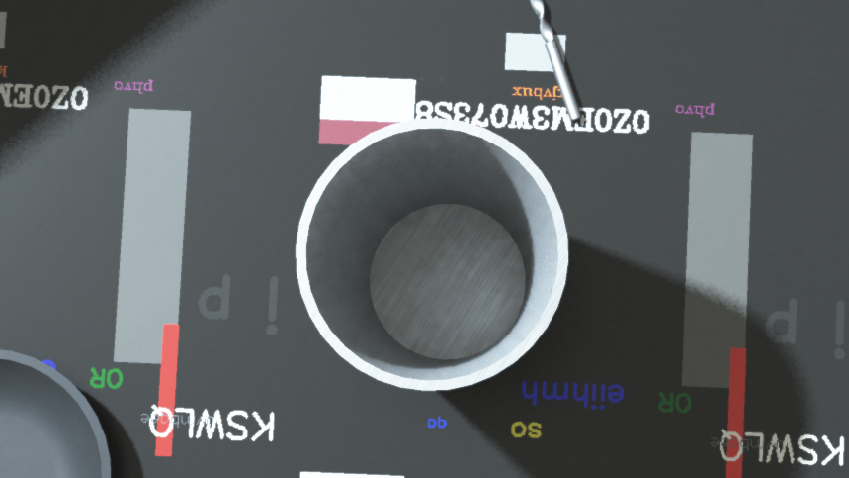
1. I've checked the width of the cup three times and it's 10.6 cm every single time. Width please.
You said it's 10.6 cm.
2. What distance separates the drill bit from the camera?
151 cm.
